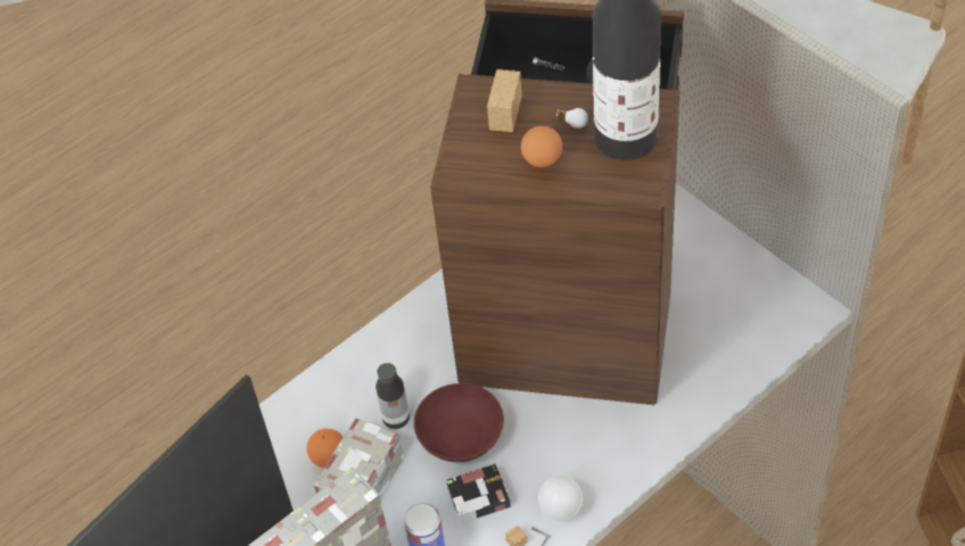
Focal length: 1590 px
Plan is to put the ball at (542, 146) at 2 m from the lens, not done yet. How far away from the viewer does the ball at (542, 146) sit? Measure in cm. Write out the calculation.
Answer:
Physical span ≈ 5.4 cm
Edge pixels: (521, 146), (561, 146)
Span in the image = 561 - 521 = 40 px
Distance = focal length * physical span / span in the image = 1590 * 5.4 / 40 = 214.7 cm
